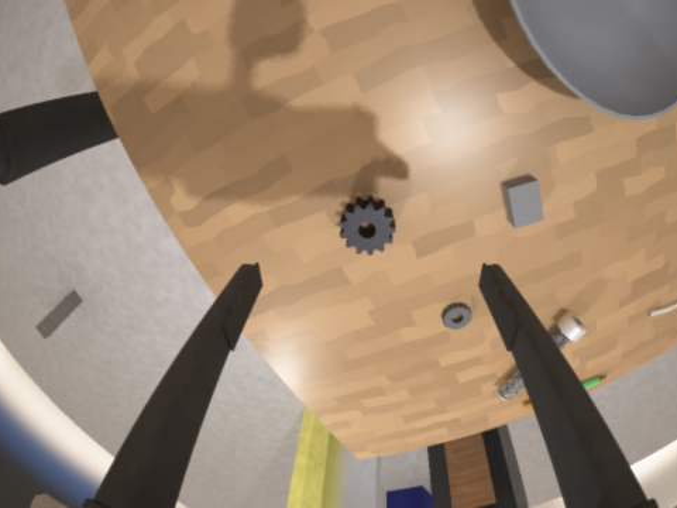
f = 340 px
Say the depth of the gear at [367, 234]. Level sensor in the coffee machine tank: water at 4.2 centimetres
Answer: ~25.8 centimetres
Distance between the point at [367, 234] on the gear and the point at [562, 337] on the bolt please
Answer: ~22.6 centimetres
